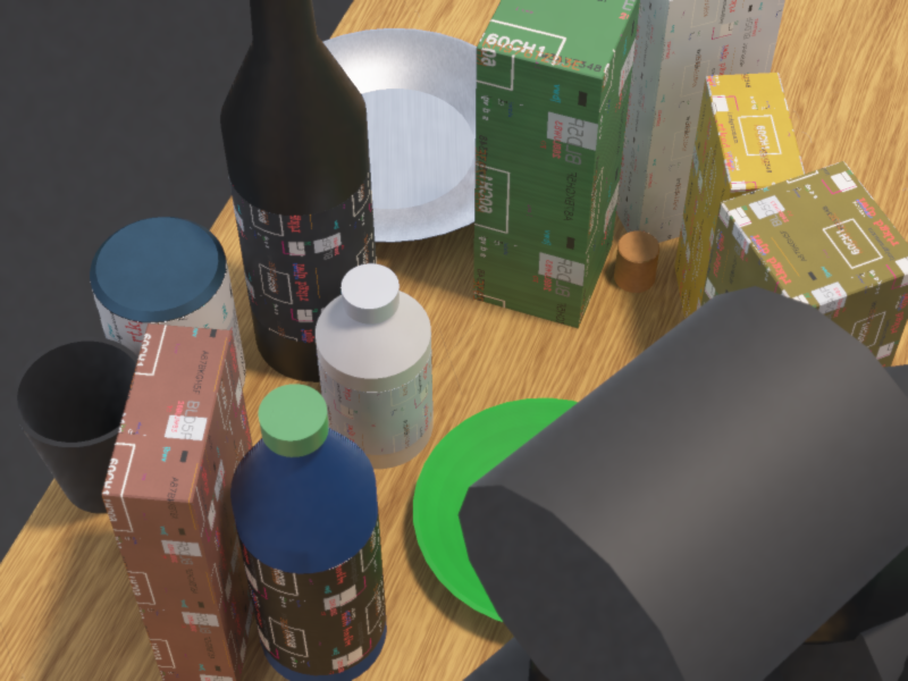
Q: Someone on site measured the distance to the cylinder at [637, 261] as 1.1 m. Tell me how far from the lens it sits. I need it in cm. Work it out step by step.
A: Distance from the camera = 110.0 cm (your figure)
Answer: 110.0 cm
